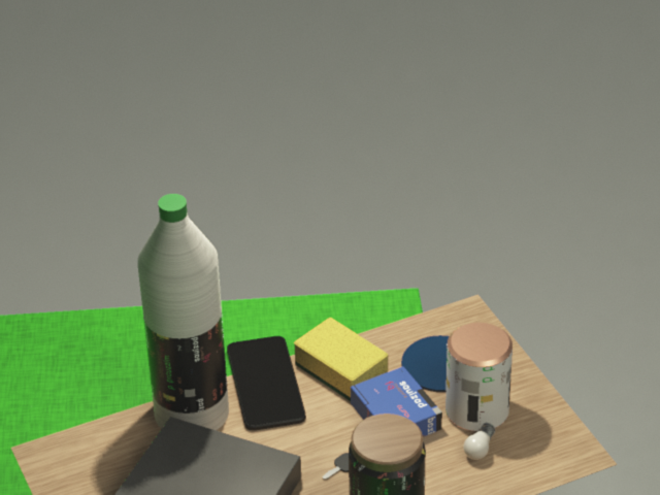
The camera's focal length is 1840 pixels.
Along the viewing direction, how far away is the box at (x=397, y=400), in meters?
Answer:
2.13 m
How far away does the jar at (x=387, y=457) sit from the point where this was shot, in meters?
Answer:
1.91 m
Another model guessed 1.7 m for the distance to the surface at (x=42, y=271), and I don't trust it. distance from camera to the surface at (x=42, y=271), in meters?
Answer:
3.63 m
